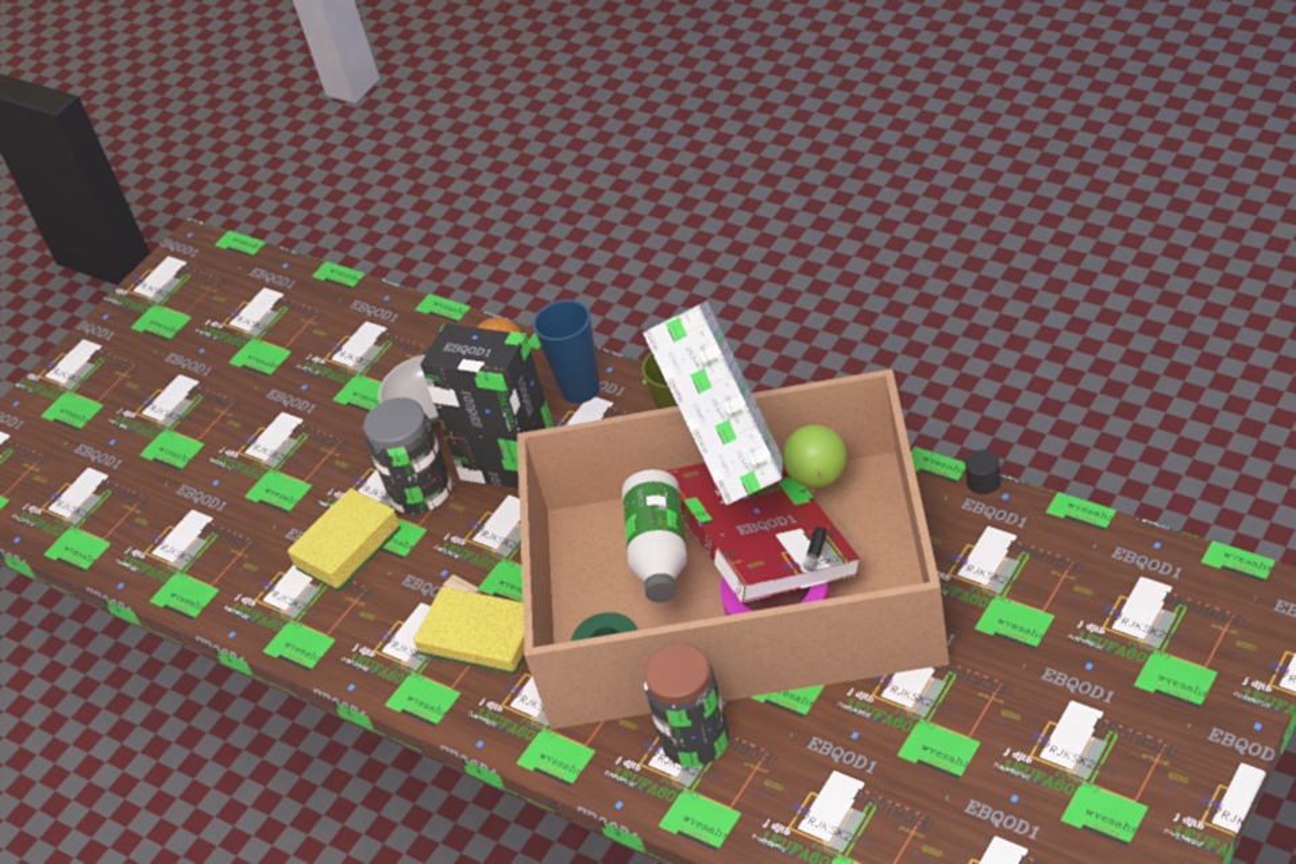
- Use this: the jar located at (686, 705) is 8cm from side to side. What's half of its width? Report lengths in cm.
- 4cm.
